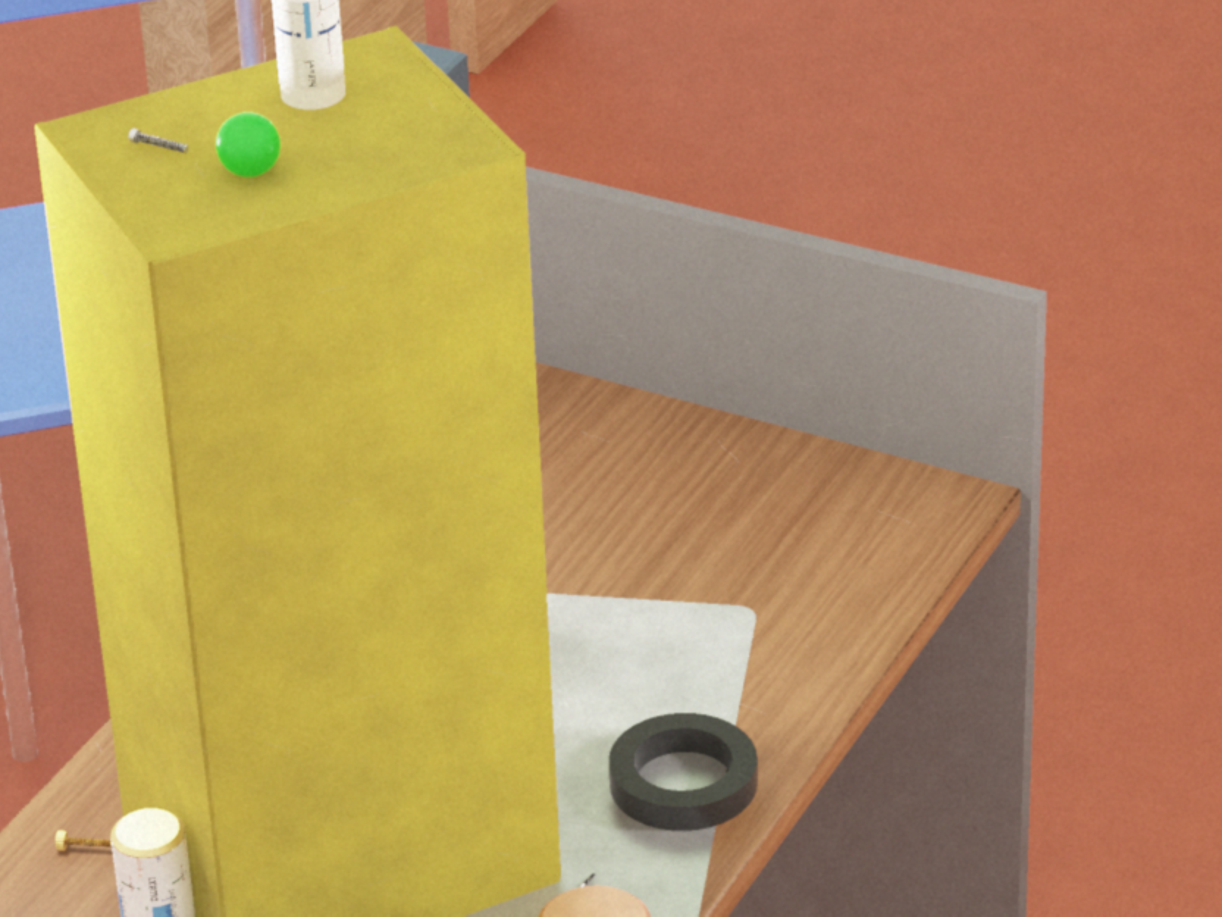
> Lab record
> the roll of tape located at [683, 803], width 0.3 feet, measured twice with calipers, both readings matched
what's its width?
0.3 feet
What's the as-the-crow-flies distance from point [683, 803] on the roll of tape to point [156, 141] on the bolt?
1.9 feet
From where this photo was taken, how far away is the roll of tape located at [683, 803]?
8.3 feet
